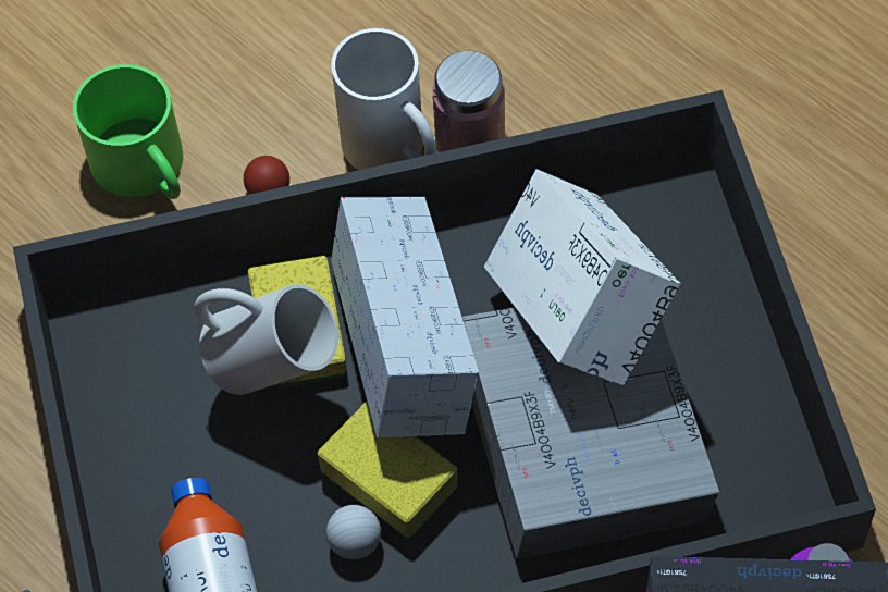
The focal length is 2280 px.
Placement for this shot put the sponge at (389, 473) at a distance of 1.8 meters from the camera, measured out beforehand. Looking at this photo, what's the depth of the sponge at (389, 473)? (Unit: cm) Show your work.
Distance ~ 180.0 cm (given)
No estimate is needed, so the answer is 180.0 cm.
